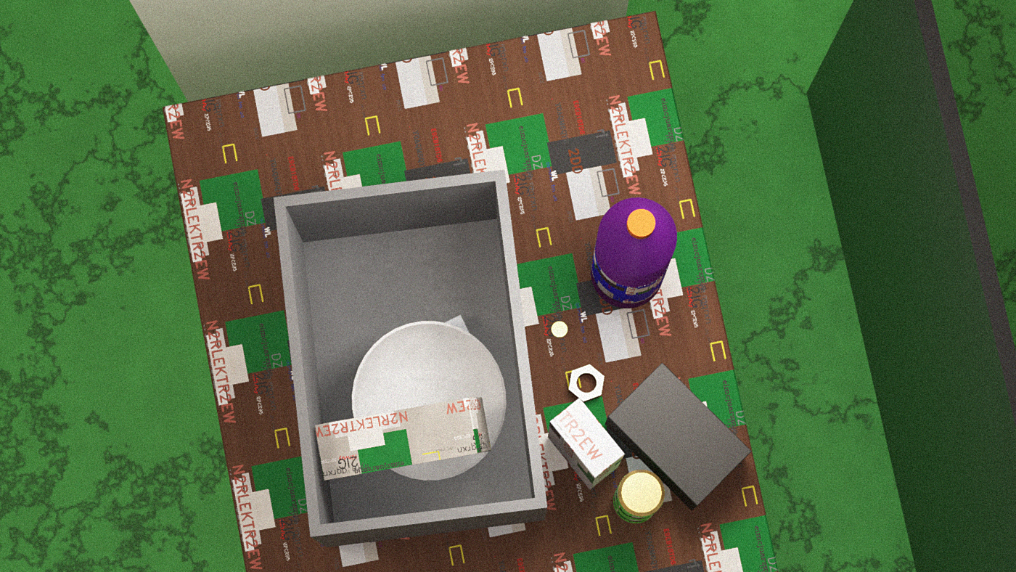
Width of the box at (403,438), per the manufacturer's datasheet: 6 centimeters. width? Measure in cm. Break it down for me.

True span ~ 6.0 cm (your figure)
No estimate is needed, so the answer is 6.0 cm.
